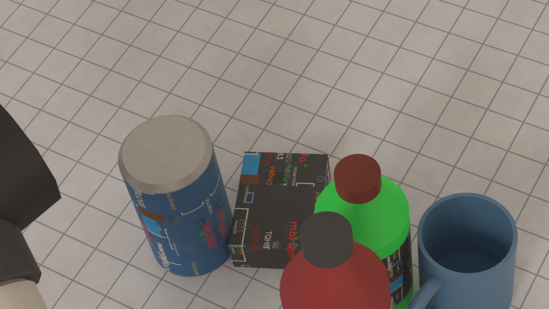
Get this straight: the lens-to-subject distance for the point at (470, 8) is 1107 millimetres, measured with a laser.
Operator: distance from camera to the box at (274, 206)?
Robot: About 961 millimetres.
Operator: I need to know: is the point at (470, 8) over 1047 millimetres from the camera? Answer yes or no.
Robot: Yes.
